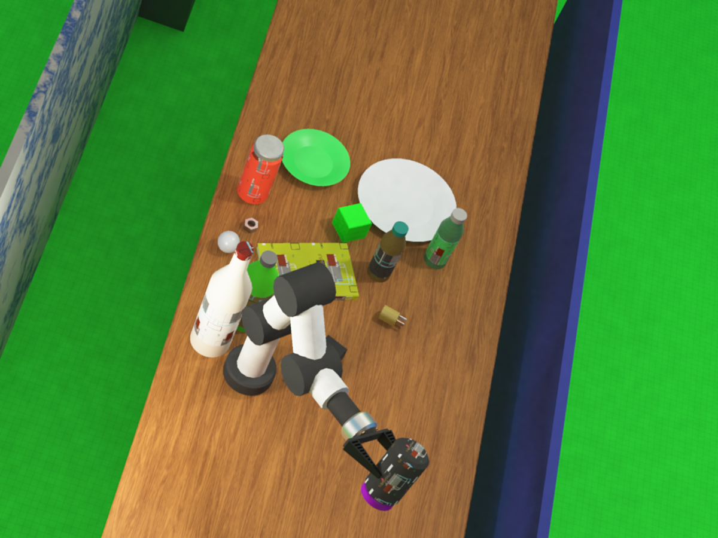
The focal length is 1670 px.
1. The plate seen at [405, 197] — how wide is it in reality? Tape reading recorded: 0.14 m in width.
0.14 m
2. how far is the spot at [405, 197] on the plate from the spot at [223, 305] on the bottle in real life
0.47 m
